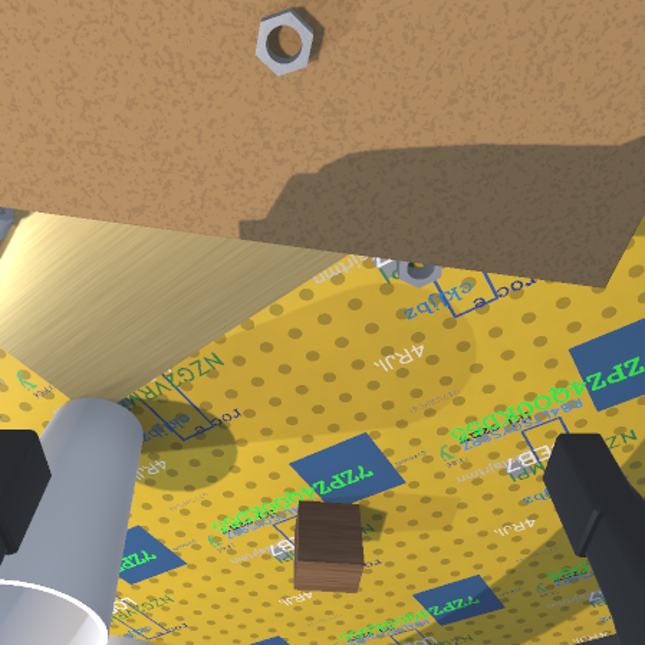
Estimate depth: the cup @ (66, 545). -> 243 mm
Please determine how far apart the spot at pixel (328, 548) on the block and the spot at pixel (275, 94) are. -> 282 mm
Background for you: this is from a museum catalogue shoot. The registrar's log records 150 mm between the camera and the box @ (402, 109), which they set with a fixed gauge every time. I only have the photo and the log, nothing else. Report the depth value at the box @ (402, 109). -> 150 mm
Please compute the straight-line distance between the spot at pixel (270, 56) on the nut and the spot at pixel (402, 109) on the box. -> 38 mm
